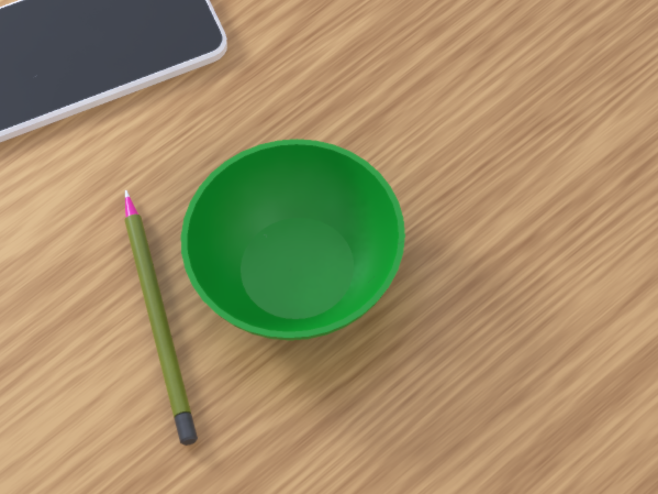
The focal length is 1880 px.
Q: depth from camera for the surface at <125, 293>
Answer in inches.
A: About 35.9 inches
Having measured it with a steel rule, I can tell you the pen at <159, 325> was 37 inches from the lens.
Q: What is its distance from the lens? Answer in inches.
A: 37 inches
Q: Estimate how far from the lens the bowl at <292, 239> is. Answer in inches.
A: About 37.9 inches
